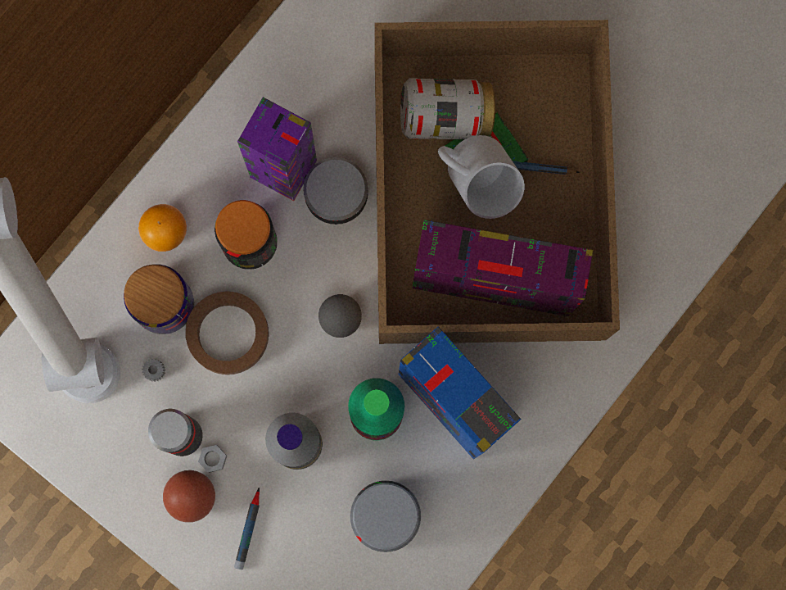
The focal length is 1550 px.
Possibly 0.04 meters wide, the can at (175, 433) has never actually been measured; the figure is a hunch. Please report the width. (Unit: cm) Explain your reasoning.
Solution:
Depth ≈ 189.5 cm
Edge pixels: (165, 451), (184, 414)
Apparent span = √((184 - 165)² + (451 - 414)²) = 42 px
Physical span = depth × apparent span / focal length = 189.5 × 42 / 1550 = 5.1 cm
